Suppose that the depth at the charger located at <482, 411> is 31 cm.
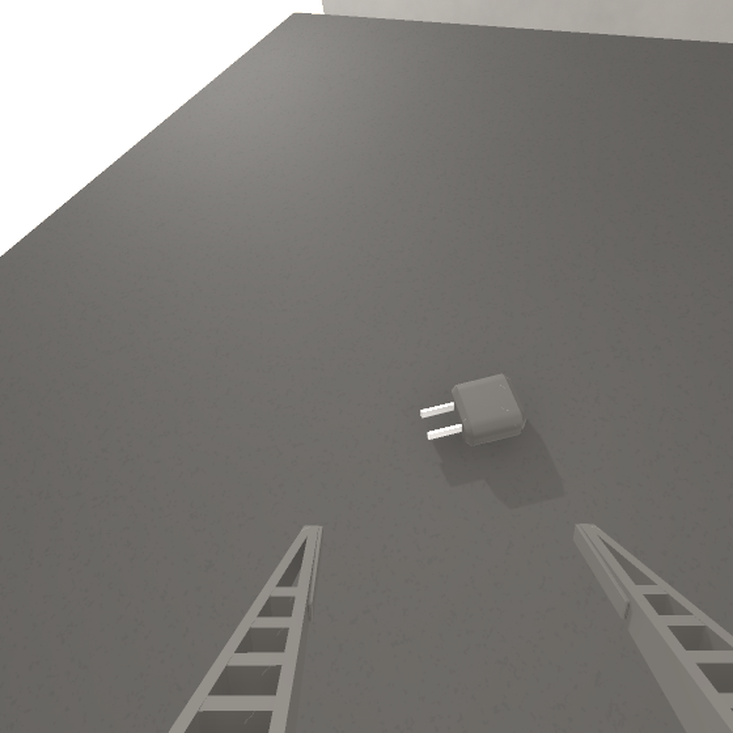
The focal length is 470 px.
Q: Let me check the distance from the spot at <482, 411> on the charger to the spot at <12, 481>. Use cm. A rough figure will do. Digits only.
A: 36
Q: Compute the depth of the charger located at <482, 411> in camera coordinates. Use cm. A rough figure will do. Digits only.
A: 31
